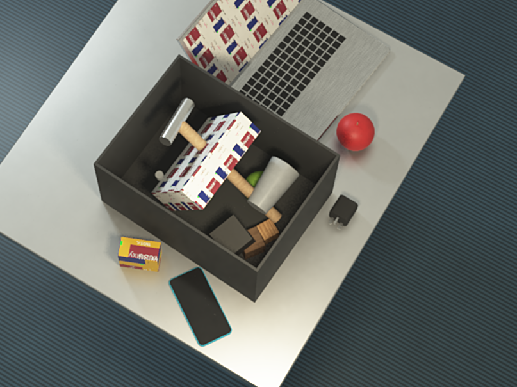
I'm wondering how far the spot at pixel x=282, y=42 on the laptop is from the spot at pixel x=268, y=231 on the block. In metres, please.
0.46
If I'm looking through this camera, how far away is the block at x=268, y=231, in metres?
2.99
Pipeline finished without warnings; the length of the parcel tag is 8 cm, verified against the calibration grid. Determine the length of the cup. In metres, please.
0.11
